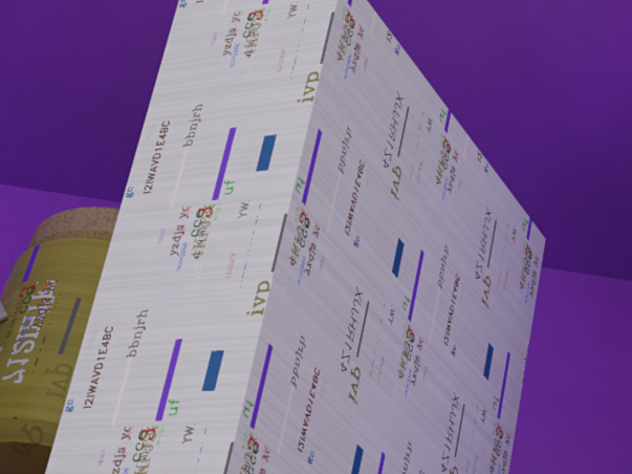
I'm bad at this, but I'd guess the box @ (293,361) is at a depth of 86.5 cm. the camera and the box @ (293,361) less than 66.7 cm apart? Yes.
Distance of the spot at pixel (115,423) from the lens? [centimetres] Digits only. 55.6
